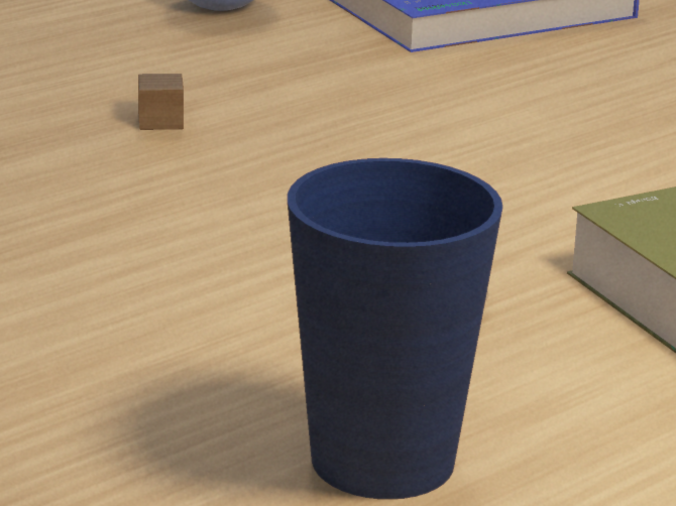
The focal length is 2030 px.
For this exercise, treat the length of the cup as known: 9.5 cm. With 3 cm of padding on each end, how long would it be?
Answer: 15.5 cm.
